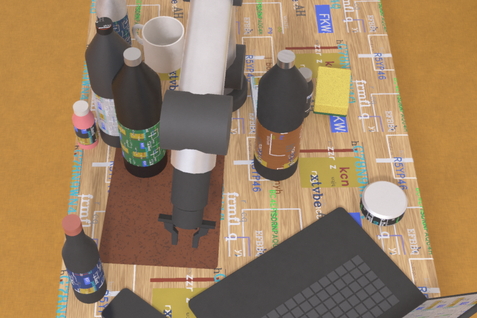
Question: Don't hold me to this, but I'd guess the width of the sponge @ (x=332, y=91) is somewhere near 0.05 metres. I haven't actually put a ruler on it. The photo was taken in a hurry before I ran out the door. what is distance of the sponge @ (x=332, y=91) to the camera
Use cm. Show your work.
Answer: Actual span ≈ 7.0 cm
Opposite edges: (315, 89), (349, 93)
Span in pixels = √((349 − 315)² + (93 − 89)²) = 34 px
Focal length ≈ 790 px
Distance from the camera = focal length × actual span / span in pixels = 790 × 7.0 / 34 = 162.6 cm
